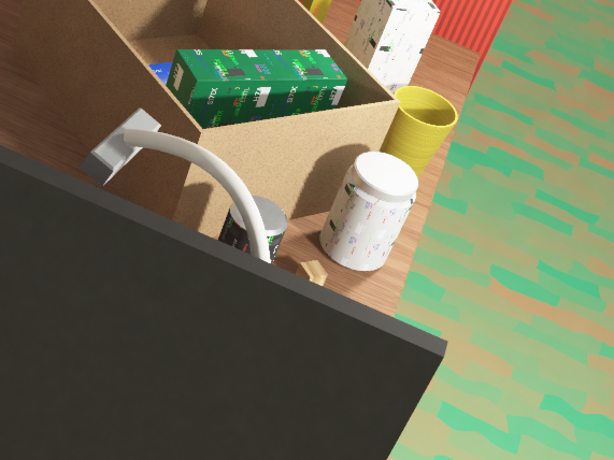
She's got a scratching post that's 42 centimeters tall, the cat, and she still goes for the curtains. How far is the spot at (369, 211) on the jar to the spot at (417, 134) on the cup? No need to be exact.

22 centimeters

